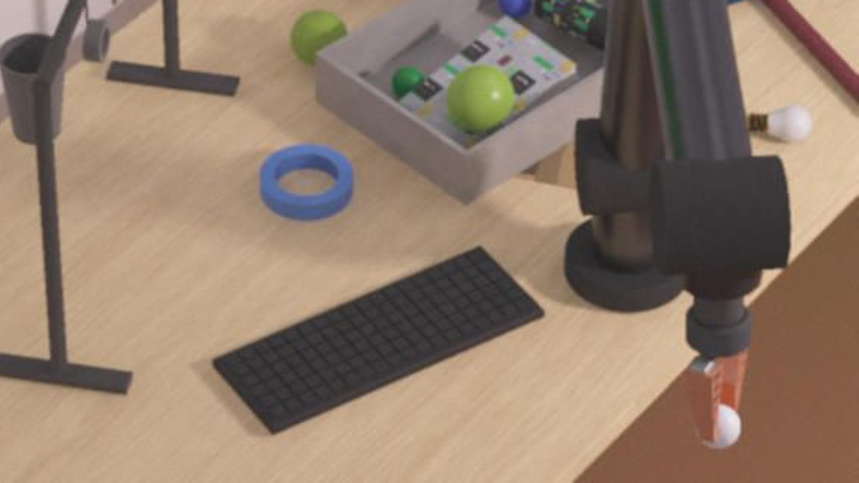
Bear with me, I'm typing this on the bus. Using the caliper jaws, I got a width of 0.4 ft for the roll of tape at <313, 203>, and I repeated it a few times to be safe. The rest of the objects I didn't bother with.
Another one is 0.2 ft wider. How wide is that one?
0.6 ft
